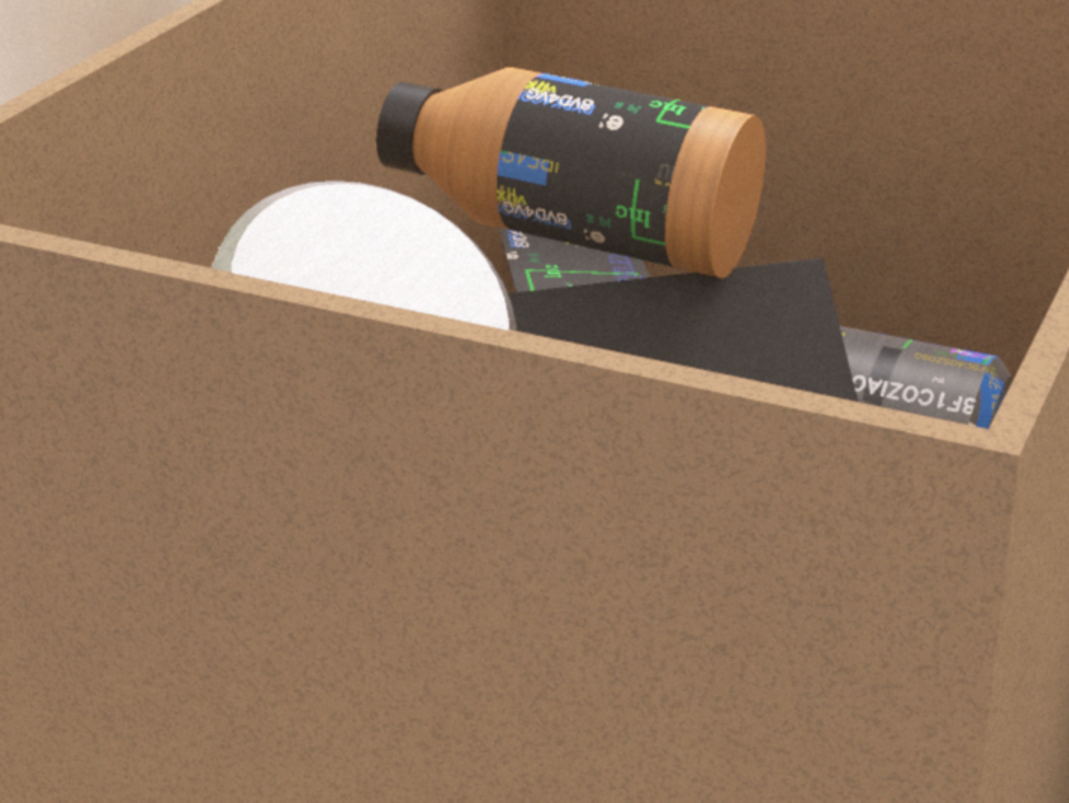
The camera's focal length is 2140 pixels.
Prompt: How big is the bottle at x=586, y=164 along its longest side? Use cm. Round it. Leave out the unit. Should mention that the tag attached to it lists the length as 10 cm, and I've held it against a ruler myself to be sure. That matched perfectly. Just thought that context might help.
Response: 10

